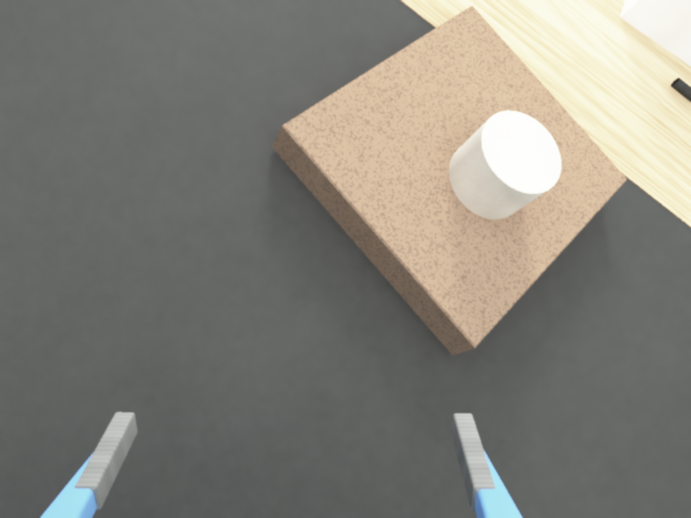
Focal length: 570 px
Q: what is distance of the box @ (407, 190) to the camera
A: 10.2 inches or so.
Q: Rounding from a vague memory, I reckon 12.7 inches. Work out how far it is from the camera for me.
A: It's 10.2 inches away.
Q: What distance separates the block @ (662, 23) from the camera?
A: Its depth is about 15 inches.
